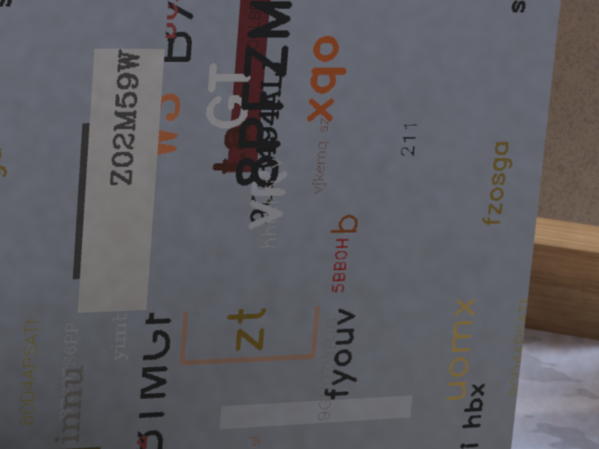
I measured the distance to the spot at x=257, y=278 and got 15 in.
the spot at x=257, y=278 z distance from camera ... 15 in.
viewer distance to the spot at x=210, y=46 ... 14.5 in.
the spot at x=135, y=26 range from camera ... 14.2 in.
